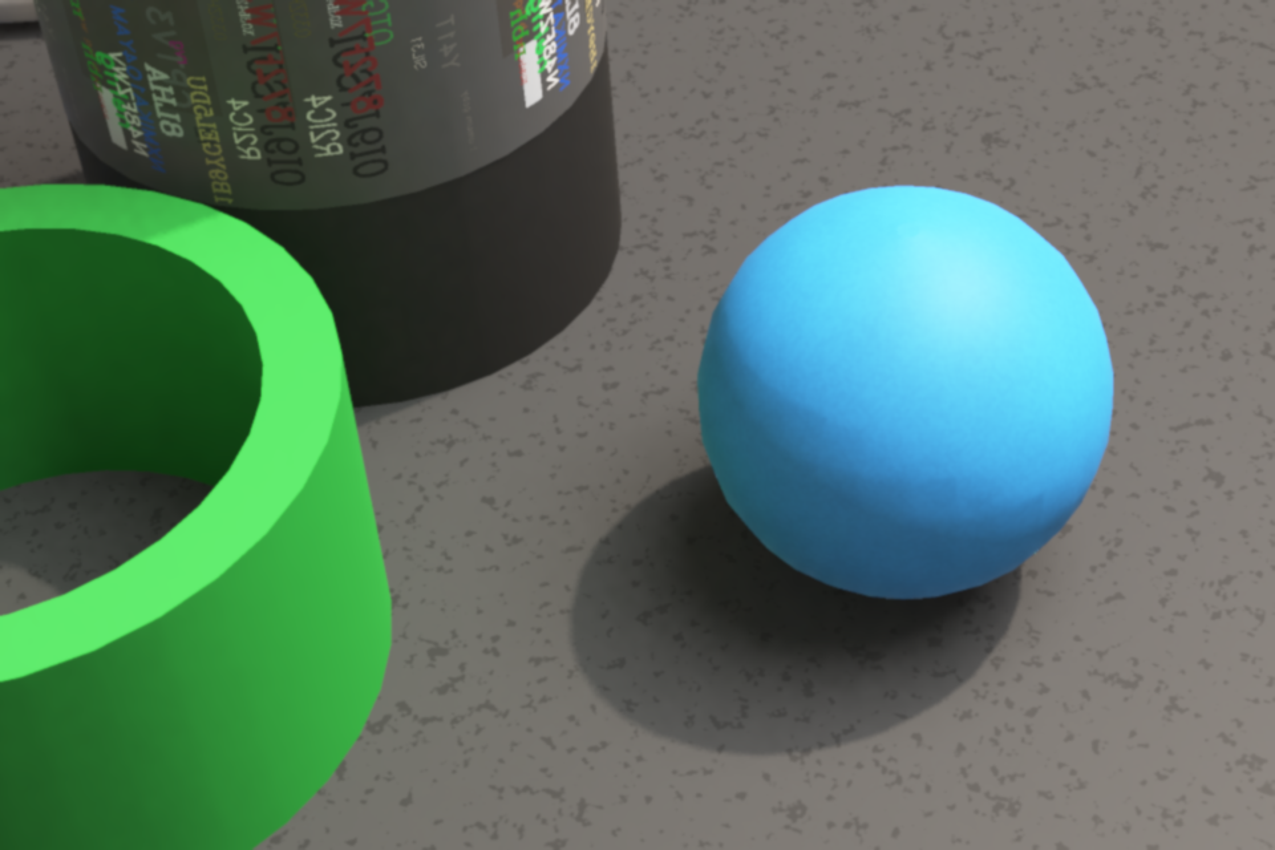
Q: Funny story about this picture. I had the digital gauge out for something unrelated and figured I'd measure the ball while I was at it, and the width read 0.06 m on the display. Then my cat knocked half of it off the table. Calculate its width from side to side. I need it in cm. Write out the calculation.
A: Actual size = 6.0 cm (from the question)
So the width is 6.0 cm.
